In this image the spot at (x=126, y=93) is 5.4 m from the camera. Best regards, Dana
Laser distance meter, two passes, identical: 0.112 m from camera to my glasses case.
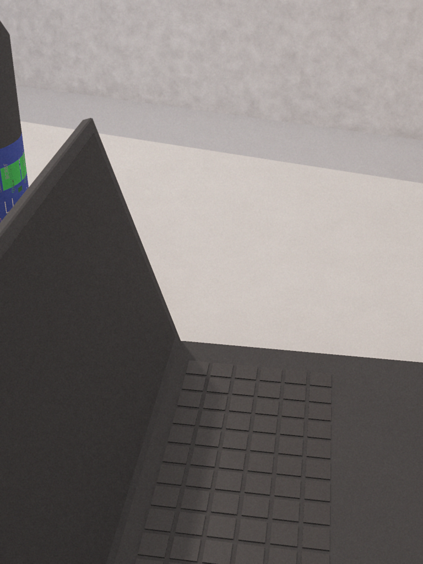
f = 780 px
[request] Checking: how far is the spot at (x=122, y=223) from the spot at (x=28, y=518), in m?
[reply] 0.328 m.
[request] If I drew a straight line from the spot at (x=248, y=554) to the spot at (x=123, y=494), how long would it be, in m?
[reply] 0.112 m.
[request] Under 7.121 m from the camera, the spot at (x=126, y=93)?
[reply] Yep.
